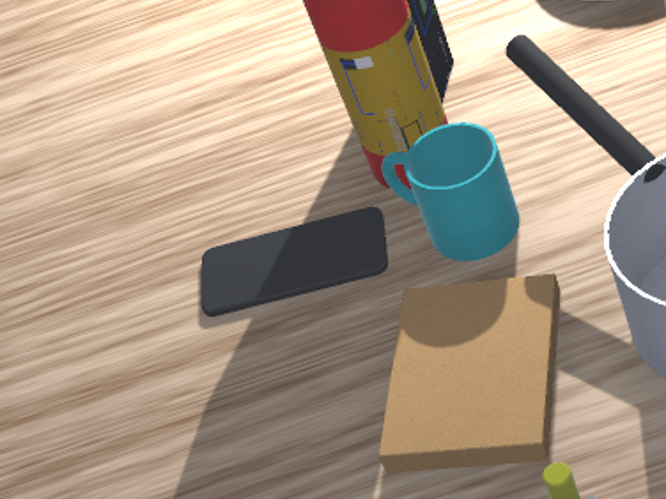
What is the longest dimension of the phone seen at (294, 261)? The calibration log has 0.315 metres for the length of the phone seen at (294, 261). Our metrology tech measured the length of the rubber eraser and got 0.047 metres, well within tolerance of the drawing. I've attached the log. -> 0.315 metres
